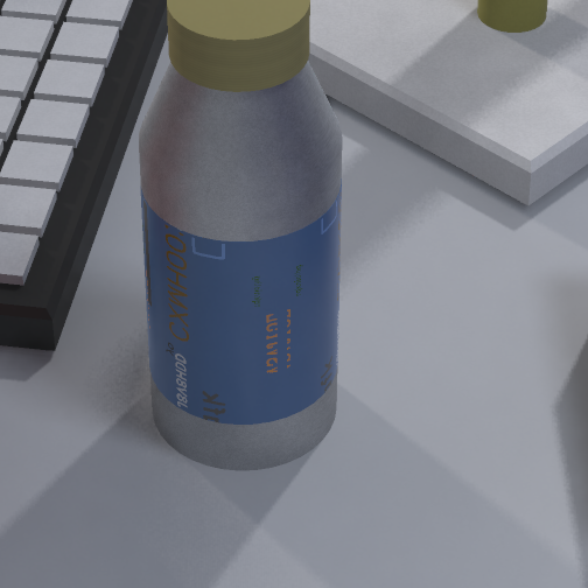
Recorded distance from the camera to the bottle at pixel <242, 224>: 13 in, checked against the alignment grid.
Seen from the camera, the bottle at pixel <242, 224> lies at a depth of 13 in.
